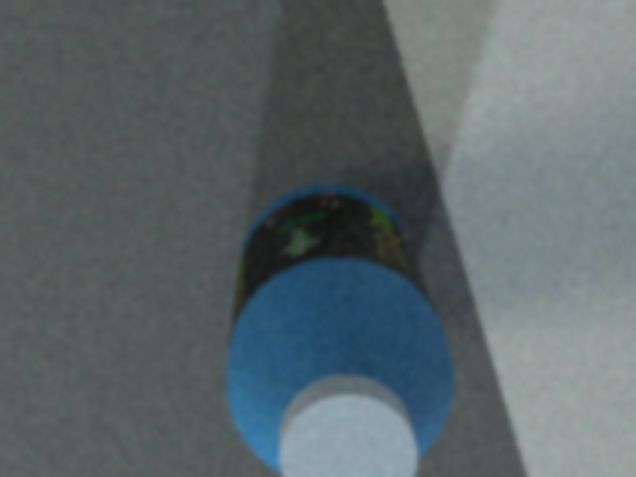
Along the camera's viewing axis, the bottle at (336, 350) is 12.8 inches out.
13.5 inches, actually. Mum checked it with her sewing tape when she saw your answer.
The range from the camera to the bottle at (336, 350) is 13.5 inches.
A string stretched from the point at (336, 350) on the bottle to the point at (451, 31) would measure 6.4 inches.
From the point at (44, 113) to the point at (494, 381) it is 7.3 inches.
